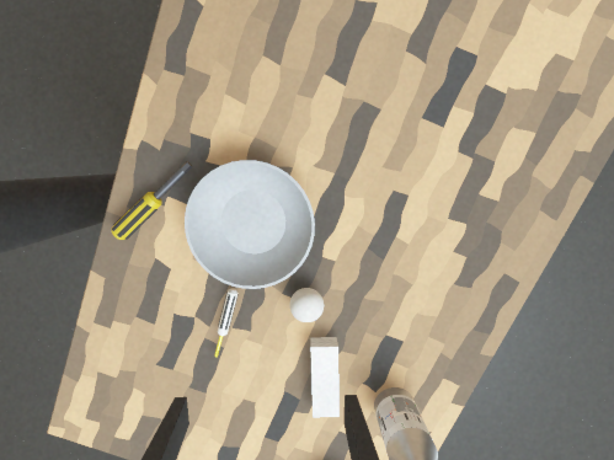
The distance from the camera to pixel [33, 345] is 1166 mm.
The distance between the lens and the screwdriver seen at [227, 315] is 425 mm.
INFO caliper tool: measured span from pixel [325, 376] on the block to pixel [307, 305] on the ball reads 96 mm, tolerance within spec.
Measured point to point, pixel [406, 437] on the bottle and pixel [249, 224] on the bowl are 273 mm apart.
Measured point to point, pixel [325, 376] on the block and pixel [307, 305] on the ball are 96 mm apart.
